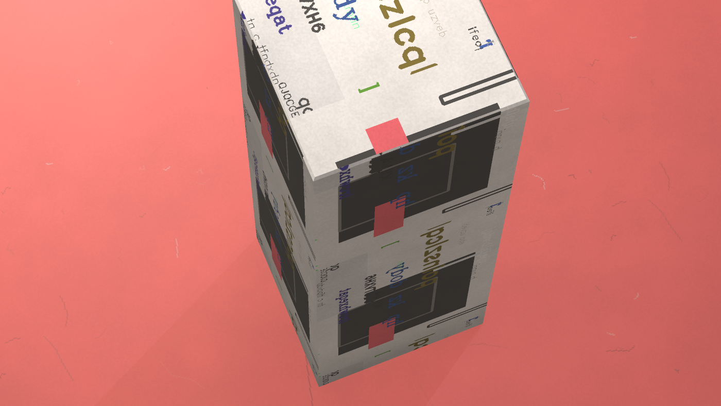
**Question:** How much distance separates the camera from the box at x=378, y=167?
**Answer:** Roughly 58.2 cm from the viewpoint.

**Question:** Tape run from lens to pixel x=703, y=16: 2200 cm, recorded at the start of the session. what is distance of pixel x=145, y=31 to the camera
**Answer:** Roughly 81.7 cm from the viewpoint.

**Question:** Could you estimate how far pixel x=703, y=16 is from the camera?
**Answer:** 2200 cm can't be right. It looks like about 82.3 cm.

